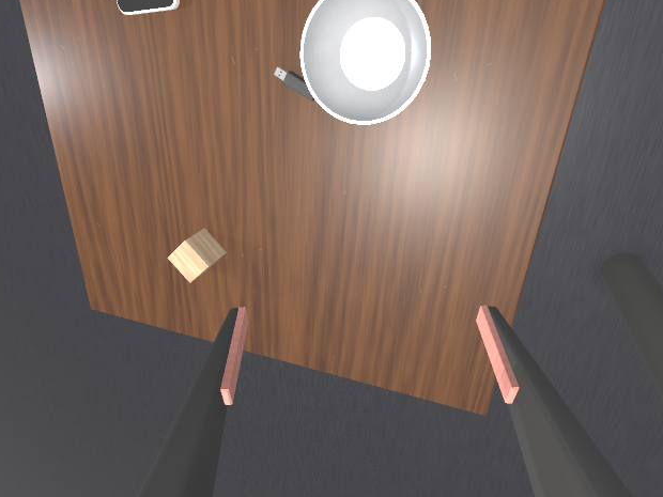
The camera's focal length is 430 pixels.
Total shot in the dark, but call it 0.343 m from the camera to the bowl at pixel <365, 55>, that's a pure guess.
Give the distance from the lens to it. The bowl at pixel <365, 55> is at a depth of 0.387 m.
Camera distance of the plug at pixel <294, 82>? Measured from the camera, the plug at pixel <294, 82> is 0.409 m away.
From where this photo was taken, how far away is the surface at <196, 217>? In camera coordinates, the surface at <196, 217> has a depth of 0.525 m.
